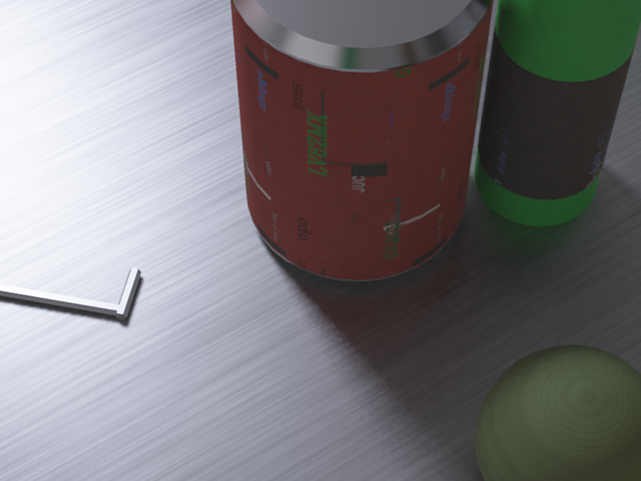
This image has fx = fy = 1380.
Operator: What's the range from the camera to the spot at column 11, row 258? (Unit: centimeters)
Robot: 45.6
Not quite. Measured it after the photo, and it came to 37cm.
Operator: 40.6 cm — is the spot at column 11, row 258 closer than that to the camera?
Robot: Yes
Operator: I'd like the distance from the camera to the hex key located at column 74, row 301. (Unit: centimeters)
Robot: 35.9
